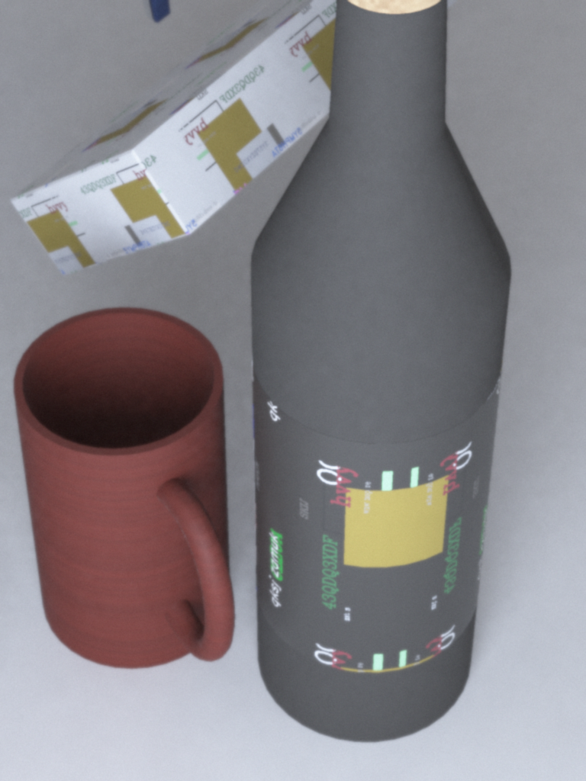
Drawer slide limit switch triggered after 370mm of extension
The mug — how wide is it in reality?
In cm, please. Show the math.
Distance from the camera: about 69.1 cm
Endpoints: (28, 493), (227, 482)
Size in the image = sqrt((227 - 28)^2 + (493 - 482)^2) = 199 px
Focal length: about 2050 px
Physical size = distance from the camera * size in the image / focal length = 69.1 * 199 / 2050 = 6.7 cm
